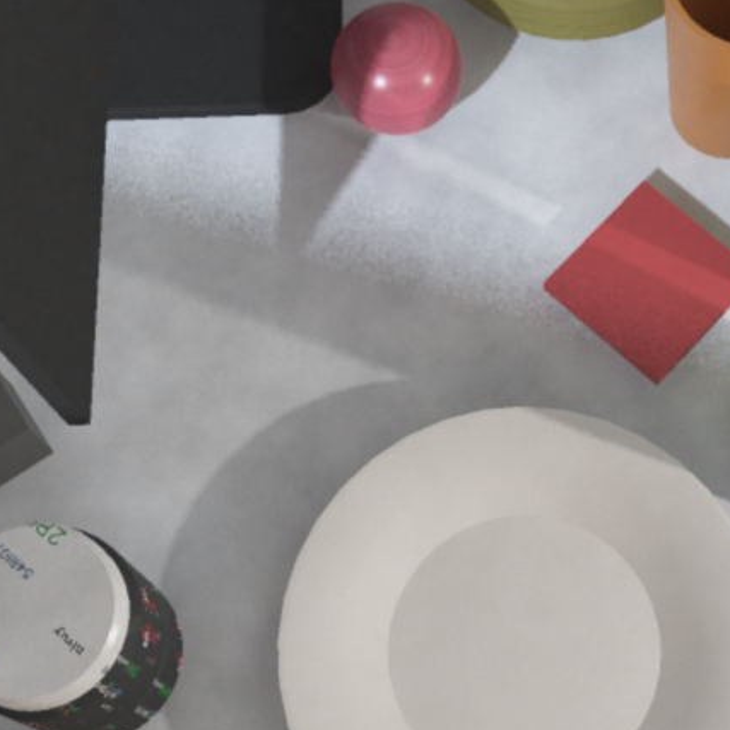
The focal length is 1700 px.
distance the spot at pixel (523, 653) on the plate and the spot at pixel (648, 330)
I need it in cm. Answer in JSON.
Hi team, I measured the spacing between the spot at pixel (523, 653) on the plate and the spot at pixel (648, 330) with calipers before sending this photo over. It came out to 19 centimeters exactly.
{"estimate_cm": 19}
